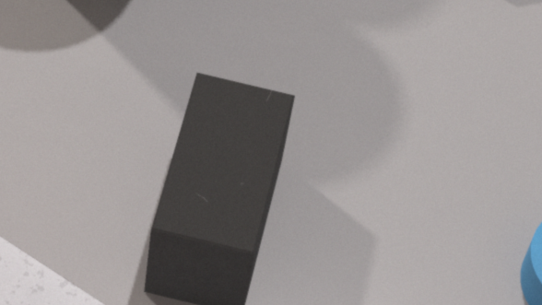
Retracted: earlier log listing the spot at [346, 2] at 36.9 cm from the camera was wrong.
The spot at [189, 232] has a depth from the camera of 73.1 cm.
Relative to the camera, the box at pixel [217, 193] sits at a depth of 74.2 cm.
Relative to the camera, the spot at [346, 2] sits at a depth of 85.7 cm.
